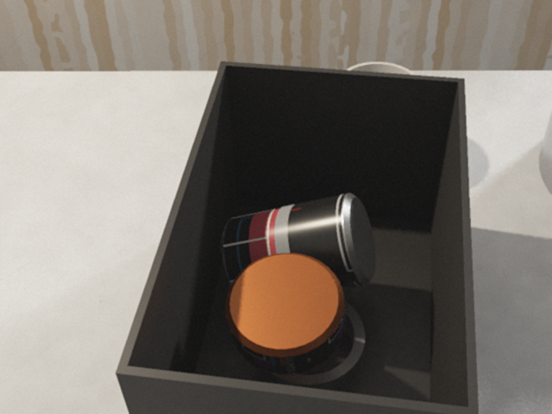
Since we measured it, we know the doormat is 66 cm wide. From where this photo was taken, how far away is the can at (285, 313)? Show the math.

True span: about 8.3 cm
Endpoints: (227, 321), (344, 305)
Span in the image = sqrt((344 - 227)^2 + (321 - 305)^2) = 118 px
Focal length: about 750 px
Distance from the camera = focal length * true span / span in the image = 750 * 8.3 / 118 = 52.8 cm
